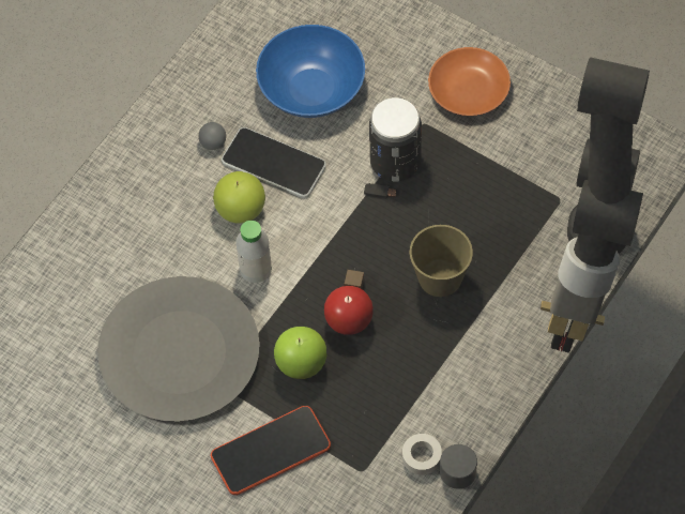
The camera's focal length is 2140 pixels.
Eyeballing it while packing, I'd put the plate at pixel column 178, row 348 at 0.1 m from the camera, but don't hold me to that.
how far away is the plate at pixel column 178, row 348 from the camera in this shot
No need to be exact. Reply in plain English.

Measured from the camera, the plate at pixel column 178, row 348 is 3.1 m away.

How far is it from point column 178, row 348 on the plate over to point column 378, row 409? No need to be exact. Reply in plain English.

Between point column 178, row 348 on the plate and point column 378, row 409, the distance is 0.3 m.

